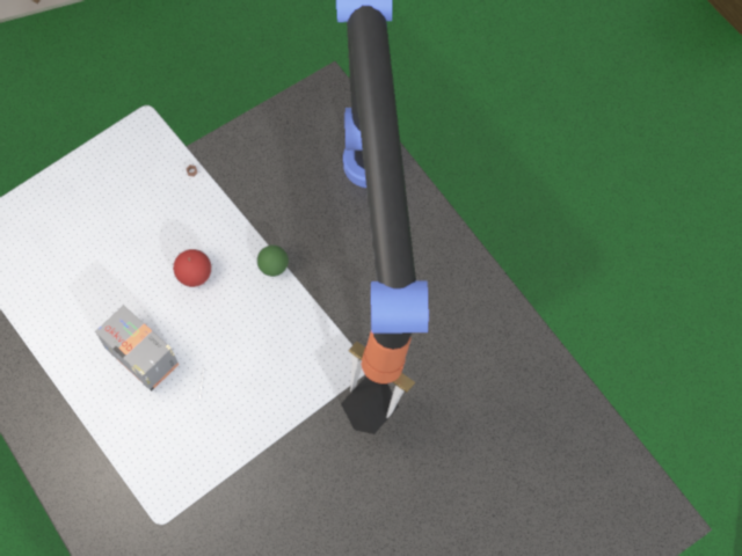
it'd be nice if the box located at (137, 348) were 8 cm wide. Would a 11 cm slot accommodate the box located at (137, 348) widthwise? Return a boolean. True
